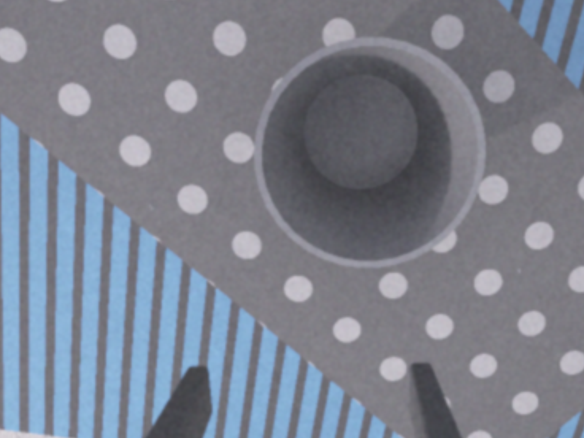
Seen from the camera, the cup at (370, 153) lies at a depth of 30.1 cm.
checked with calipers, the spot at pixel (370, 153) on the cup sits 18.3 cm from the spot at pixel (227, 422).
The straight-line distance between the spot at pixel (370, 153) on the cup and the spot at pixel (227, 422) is 18.3 cm.
